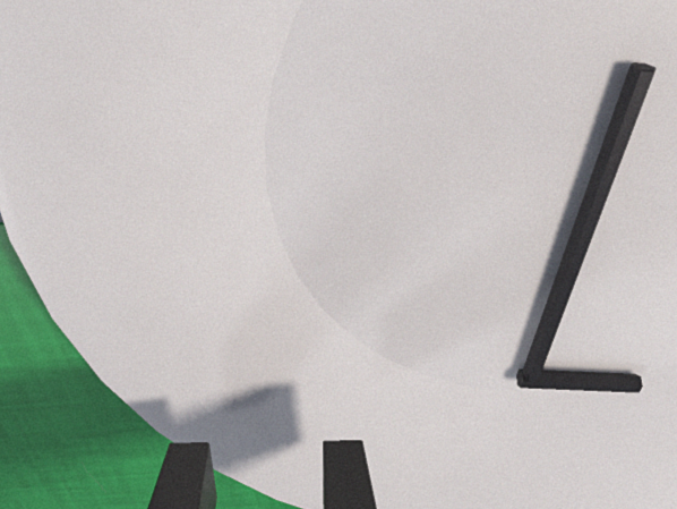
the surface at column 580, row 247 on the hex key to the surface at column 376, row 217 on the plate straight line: 4.3 cm.
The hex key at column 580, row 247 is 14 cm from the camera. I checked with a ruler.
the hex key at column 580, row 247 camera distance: 14 cm.
